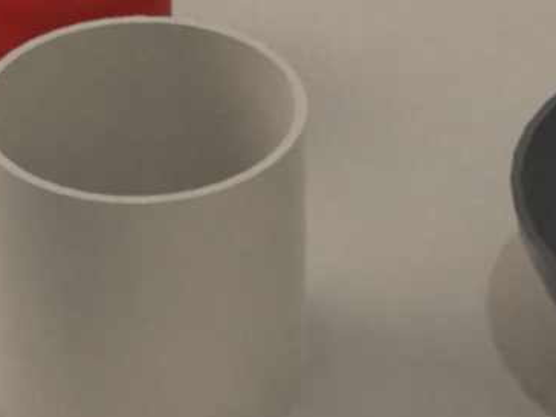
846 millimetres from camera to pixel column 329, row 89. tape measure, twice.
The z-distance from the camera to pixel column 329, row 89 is 846 millimetres.
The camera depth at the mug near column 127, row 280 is 698 millimetres.
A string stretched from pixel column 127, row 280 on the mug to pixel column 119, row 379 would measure 26 millimetres.
